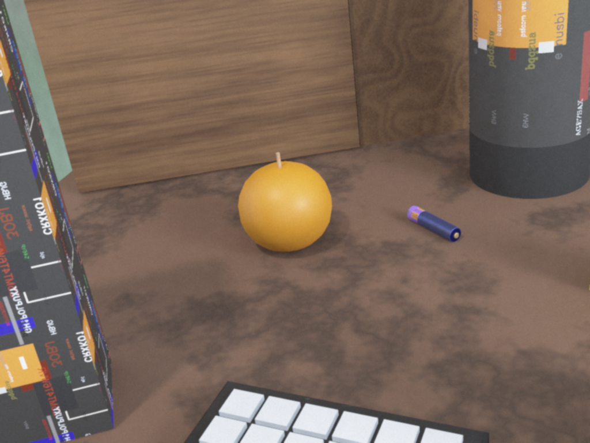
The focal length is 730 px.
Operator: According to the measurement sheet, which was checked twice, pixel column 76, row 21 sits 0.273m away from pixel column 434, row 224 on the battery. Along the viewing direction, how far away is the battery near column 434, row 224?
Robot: 0.432m
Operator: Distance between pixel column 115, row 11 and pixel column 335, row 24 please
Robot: 0.151m
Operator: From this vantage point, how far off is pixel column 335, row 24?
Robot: 0.516m
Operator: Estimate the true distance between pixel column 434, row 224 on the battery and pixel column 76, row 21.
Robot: 0.273m
